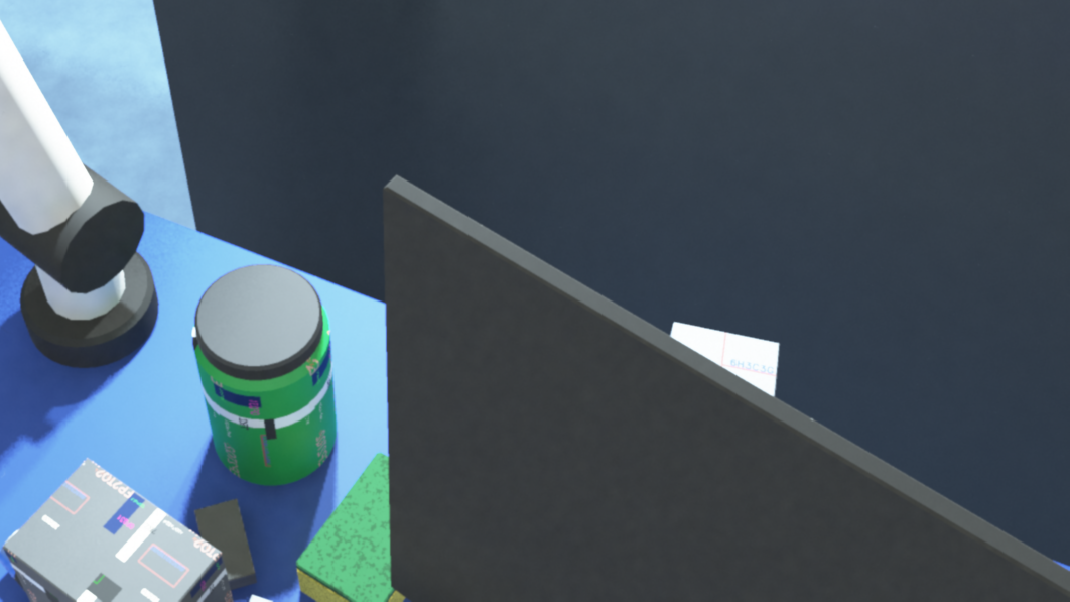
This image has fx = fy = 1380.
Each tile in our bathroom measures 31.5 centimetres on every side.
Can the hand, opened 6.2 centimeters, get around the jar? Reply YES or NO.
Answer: NO
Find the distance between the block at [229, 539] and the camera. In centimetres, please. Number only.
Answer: 87.5
